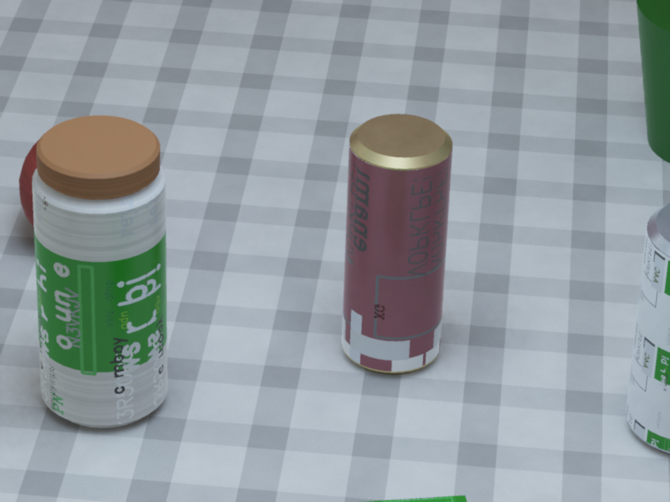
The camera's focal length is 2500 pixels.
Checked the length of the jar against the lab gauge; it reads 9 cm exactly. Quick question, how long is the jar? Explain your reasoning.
Physical size = 9.0 cm (from the question)
So the length is 9.0 cm.
